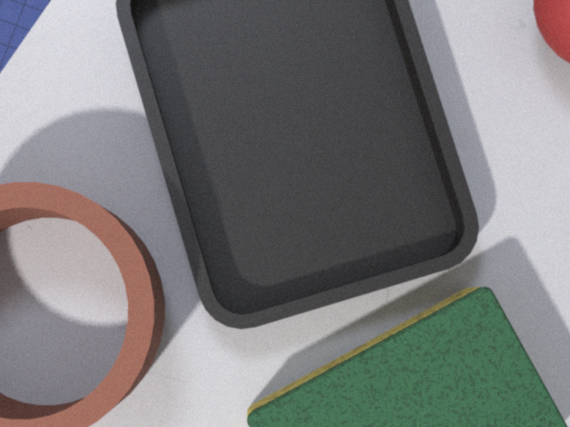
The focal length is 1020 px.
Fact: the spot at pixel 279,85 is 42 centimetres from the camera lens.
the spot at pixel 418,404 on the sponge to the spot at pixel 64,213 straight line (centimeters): 15
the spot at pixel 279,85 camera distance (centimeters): 42
